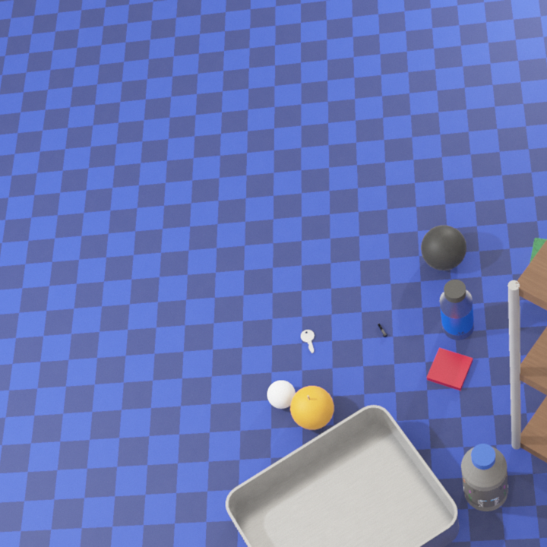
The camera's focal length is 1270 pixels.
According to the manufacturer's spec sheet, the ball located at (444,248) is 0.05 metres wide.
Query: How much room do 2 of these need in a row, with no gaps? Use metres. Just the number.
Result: 0.1
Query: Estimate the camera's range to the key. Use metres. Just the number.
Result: 1.44
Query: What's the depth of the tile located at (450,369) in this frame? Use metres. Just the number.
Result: 1.39
